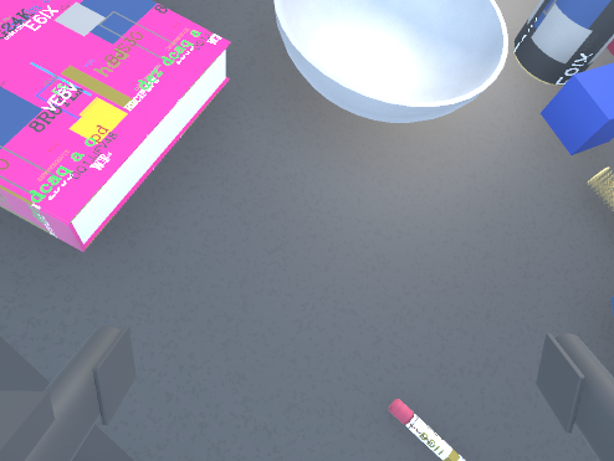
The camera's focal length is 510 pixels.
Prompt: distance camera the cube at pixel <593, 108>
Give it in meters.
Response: 0.301

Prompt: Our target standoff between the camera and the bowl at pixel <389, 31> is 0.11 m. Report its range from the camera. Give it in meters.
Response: 0.342

